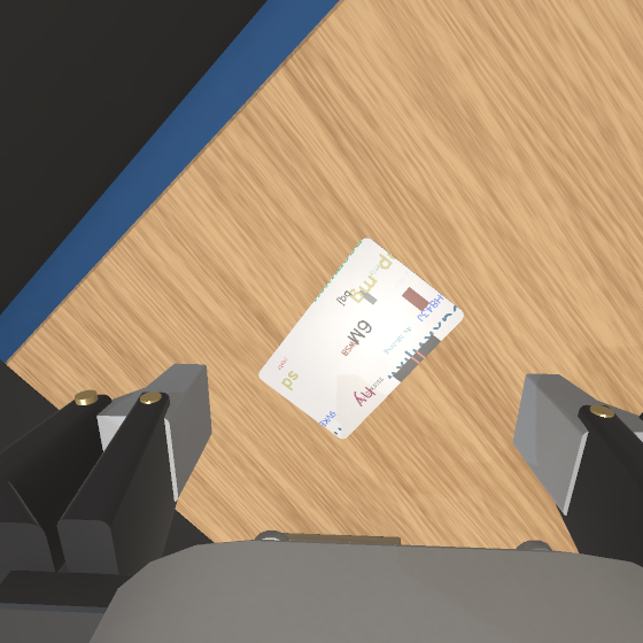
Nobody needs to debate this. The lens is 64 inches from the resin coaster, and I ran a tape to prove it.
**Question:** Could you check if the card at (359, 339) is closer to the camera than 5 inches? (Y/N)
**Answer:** N.

